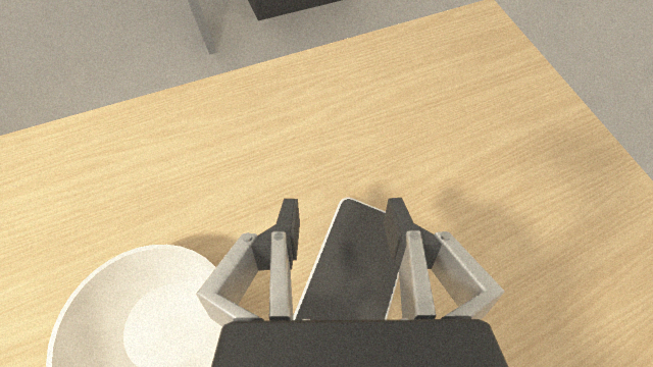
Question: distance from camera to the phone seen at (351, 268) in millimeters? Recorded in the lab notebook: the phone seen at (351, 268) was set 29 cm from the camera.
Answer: 290 millimeters.

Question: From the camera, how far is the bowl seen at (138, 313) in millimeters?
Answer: 263 millimeters.

